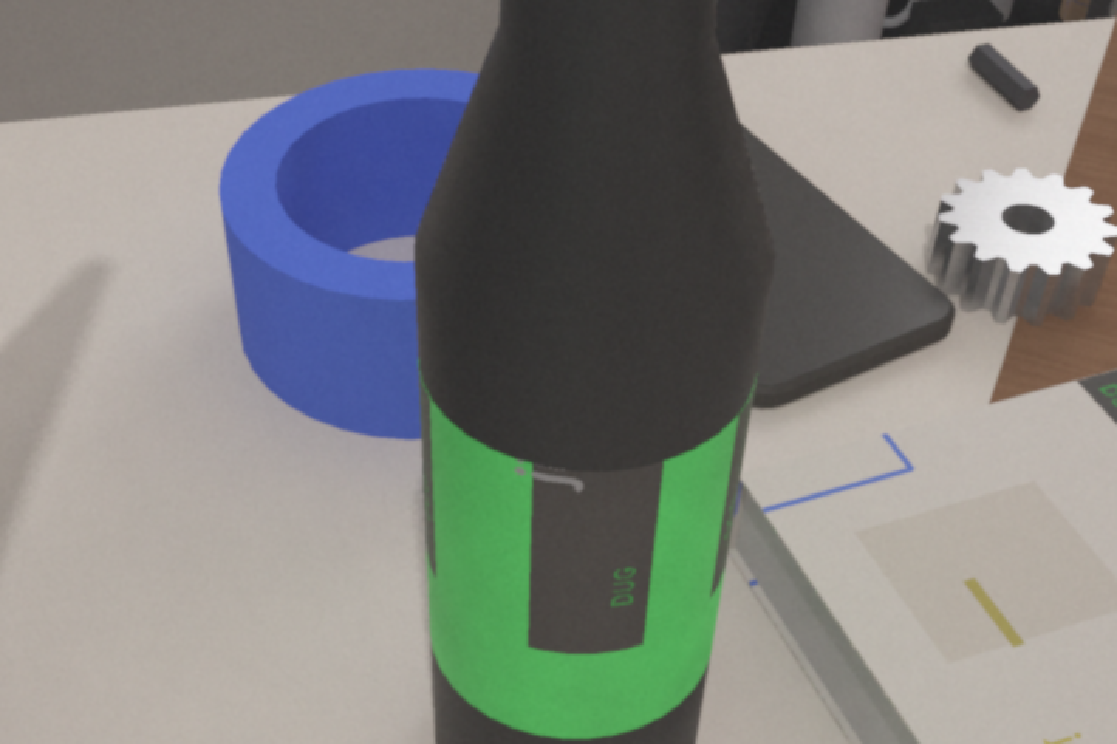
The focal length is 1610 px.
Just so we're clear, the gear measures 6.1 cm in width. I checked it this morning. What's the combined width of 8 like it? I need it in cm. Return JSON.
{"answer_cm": 48.8}
